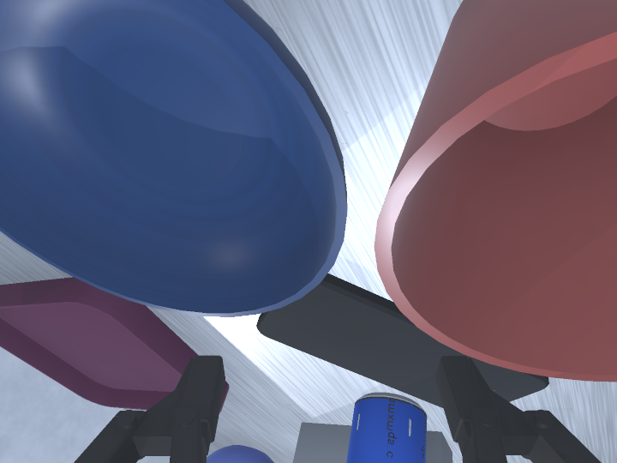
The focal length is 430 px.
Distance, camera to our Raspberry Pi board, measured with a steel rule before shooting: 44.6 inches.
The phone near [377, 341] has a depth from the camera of 9.4 inches.
